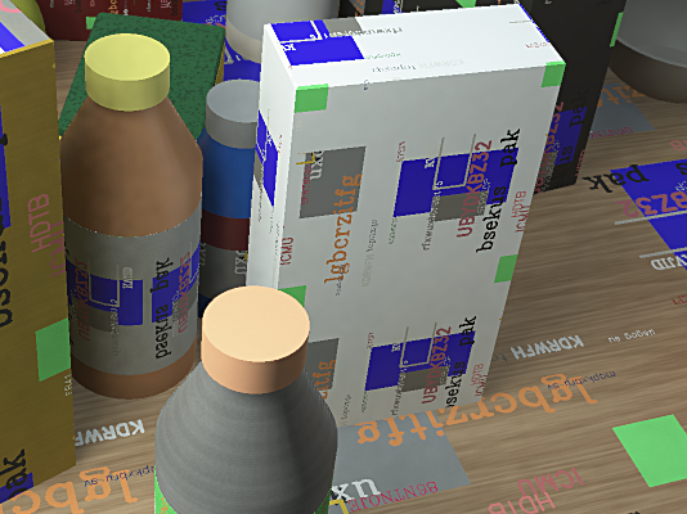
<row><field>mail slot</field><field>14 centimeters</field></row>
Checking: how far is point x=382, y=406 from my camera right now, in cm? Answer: 54.5 centimeters
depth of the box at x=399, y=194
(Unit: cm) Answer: 46.6 centimeters
